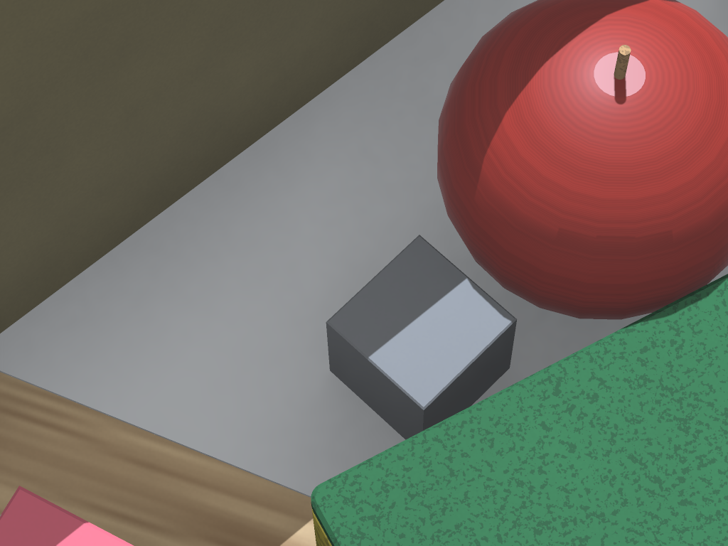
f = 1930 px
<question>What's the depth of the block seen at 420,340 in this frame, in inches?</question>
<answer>17.1 inches</answer>
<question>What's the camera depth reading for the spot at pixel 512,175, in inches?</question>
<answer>16.4 inches</answer>
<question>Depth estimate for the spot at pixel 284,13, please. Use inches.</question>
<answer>17.7 inches</answer>
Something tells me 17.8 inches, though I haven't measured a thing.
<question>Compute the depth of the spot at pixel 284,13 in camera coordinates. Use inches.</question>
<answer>17.7 inches</answer>
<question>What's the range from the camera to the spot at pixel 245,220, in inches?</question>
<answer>18.9 inches</answer>
